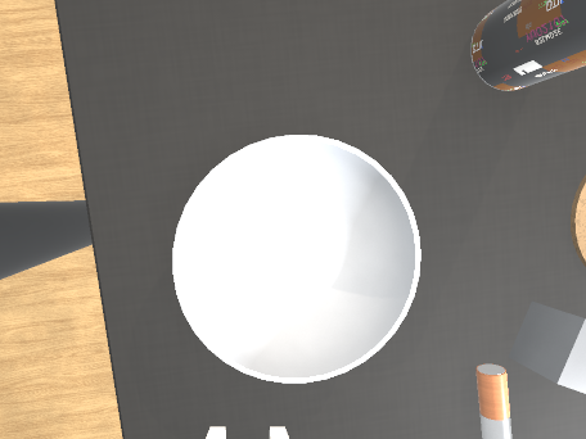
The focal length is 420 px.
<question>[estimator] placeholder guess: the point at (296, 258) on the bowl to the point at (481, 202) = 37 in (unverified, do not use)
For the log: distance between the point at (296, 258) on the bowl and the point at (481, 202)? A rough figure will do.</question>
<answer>5 in</answer>
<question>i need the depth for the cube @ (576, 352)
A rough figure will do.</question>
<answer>11 in</answer>
